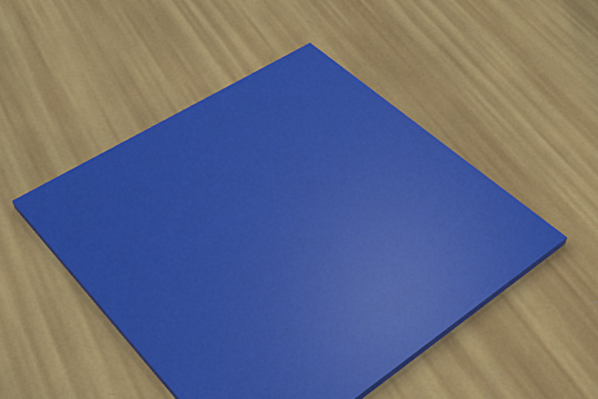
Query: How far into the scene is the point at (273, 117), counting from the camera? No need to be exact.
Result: 11 inches
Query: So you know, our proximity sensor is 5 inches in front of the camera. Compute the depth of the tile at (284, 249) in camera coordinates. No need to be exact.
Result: 9 inches
